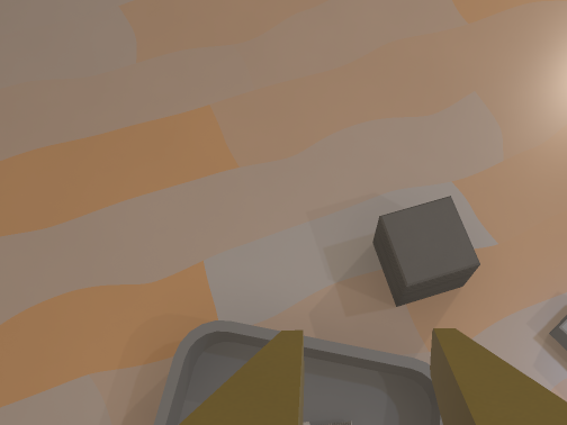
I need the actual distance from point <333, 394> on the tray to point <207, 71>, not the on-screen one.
23.7 cm
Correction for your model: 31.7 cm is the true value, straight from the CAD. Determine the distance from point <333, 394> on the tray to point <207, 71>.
31.7 cm
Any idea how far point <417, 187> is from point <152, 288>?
23.8 cm
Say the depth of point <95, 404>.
45.5 cm
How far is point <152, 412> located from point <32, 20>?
39.5 cm
